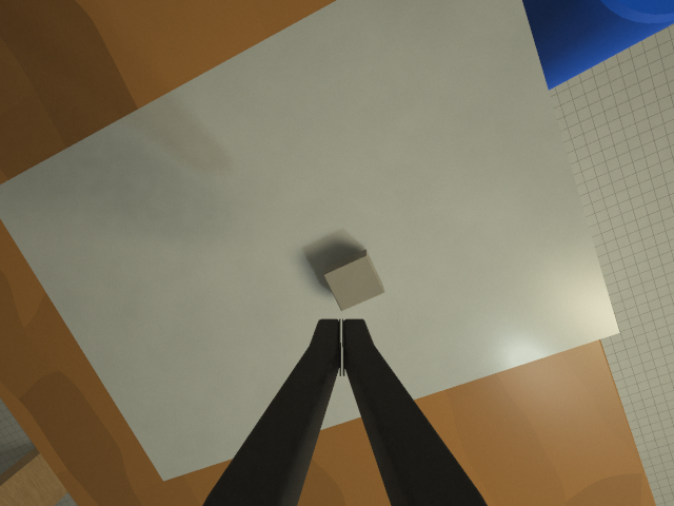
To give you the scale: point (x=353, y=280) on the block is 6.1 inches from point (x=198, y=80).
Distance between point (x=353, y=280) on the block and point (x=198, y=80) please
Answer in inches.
6.1 inches
